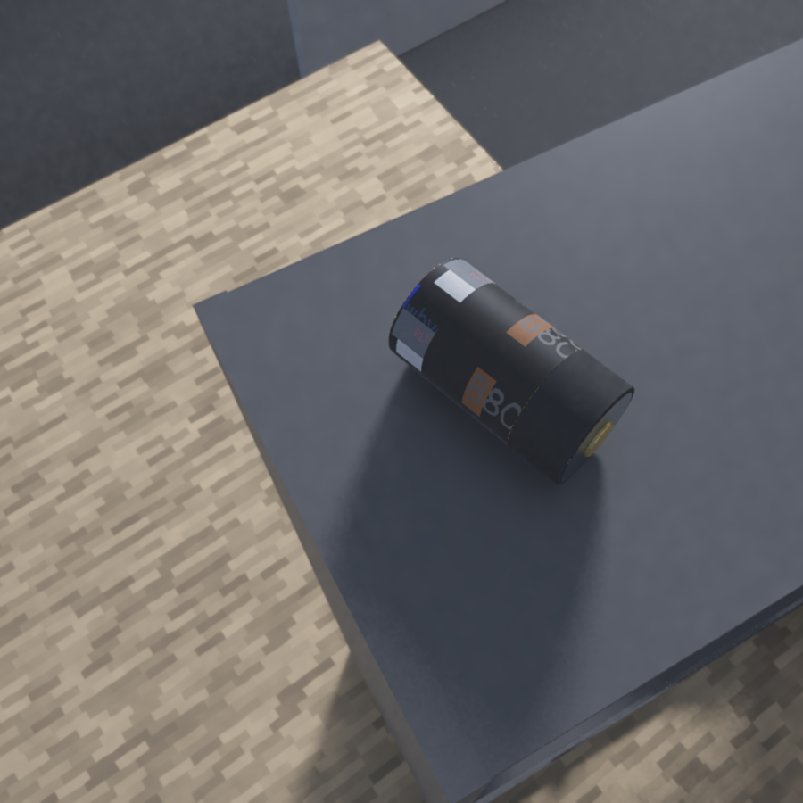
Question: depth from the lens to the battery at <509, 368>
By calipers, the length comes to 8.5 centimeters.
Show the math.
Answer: Actual size = 8.5 cm (your figure)
Edge pixels: (407, 295), (602, 441)
Size in pixels = sqrt((602 - 407)^2 + (441 - 295)^2) = 244 px
Focal length: about 900 px
Depth = focal length * actual size / size in pixels = 900 * 8.5 / 244 = 31.4 cm
